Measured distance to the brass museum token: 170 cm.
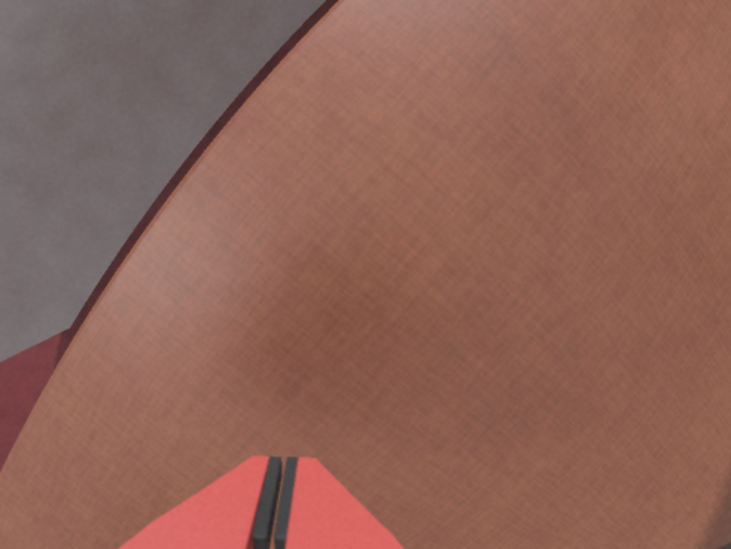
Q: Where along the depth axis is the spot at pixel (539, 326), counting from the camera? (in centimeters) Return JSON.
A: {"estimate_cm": 14.5}
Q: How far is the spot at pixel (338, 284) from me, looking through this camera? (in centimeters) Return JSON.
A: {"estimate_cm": 13.8}
